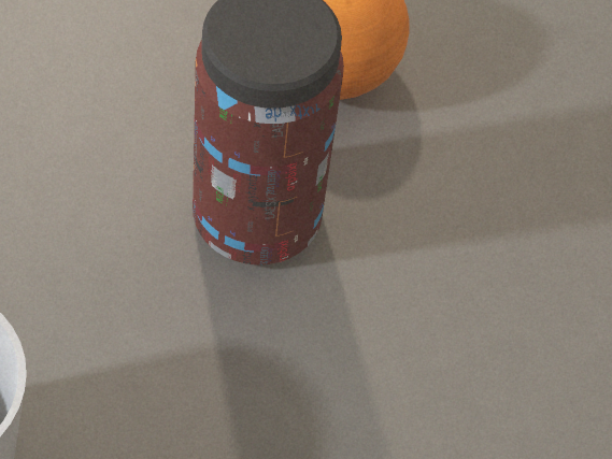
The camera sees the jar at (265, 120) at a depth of 64.5 cm.
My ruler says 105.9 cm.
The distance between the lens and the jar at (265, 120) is 105.9 cm.
